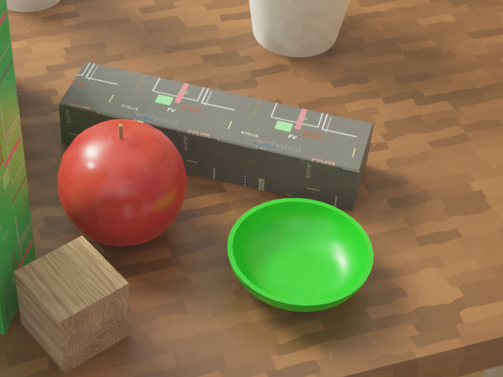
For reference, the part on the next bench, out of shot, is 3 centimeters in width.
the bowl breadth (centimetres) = 9
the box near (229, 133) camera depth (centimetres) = 71
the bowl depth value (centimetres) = 68
